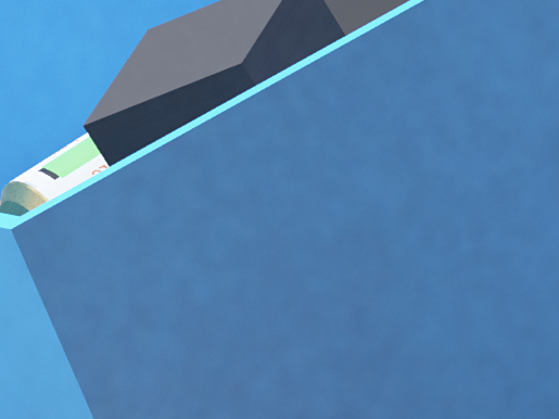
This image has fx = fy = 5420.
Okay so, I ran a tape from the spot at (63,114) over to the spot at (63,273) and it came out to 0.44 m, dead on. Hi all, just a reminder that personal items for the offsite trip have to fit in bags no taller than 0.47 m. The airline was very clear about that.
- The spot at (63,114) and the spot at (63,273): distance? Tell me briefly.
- Straight line: 0.44 m.
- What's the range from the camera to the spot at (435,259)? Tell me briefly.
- 1.34 m from the camera.
